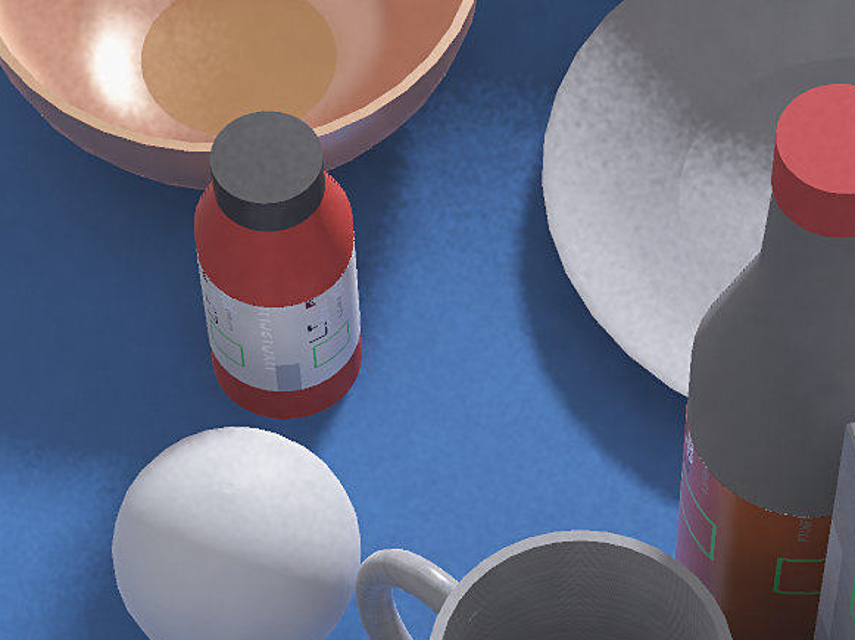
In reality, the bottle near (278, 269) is 0.042 m wide.
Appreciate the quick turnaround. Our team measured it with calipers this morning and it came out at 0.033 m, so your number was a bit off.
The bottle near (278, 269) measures 0.033 m across.
